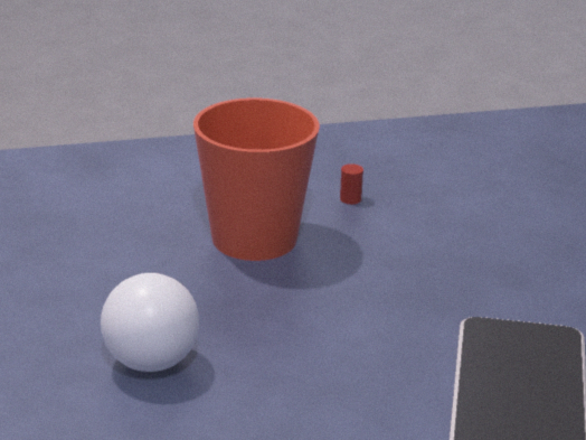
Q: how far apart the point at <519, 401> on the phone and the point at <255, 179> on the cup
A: Looks like 22.4 cm.
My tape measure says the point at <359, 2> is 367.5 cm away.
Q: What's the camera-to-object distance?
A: 367.5 cm, going by the figure you gave.
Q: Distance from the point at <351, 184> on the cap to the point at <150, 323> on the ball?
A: I get 25.8 cm.
